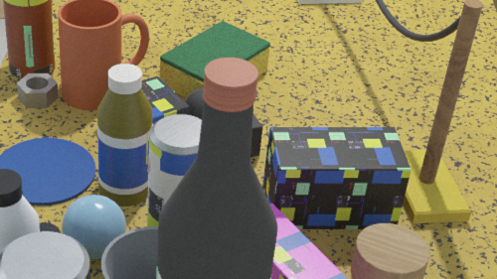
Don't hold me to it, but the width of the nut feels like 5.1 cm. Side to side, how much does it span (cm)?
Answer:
The nut: about 4.3 cm.
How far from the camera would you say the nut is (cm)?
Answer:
Looks like 98.9 cm.
